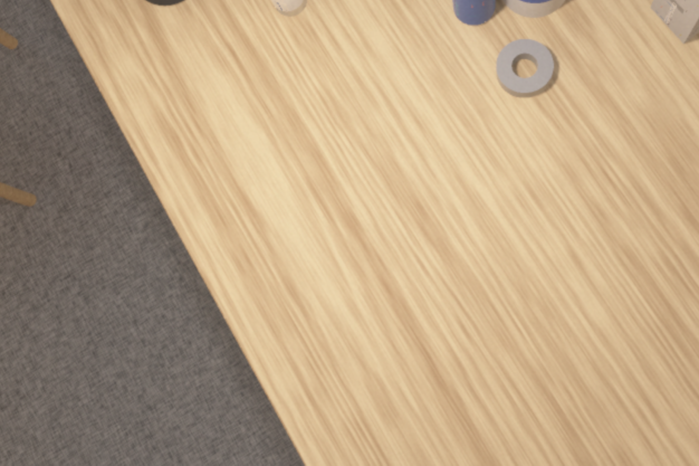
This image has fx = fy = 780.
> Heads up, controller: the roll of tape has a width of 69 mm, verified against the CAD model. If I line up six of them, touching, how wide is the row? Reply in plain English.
That would be 414 mm.
